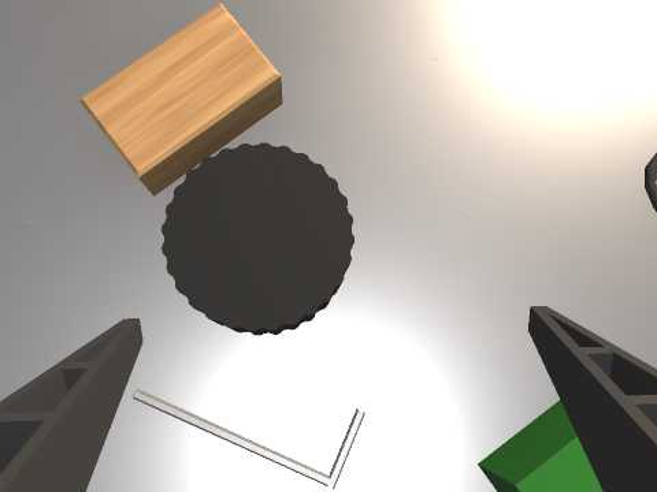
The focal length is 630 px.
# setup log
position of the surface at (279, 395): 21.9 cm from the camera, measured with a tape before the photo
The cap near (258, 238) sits 19.7 cm from the camera.
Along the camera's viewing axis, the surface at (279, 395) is 21.9 cm out.
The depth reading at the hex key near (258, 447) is 21.2 cm.
